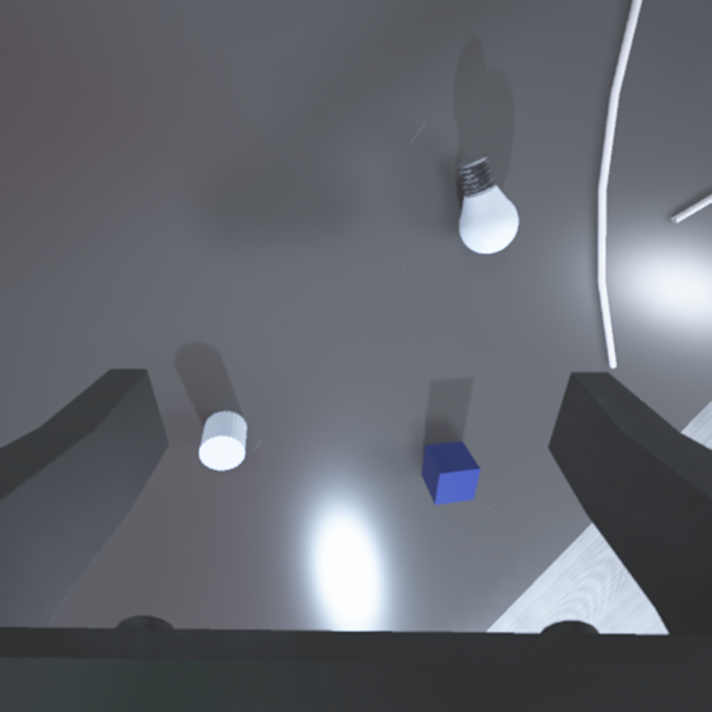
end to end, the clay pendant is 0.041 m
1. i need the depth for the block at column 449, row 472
0.249 m.
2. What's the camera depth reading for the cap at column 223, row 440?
0.212 m.
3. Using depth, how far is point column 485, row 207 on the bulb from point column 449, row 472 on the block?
0.153 m.
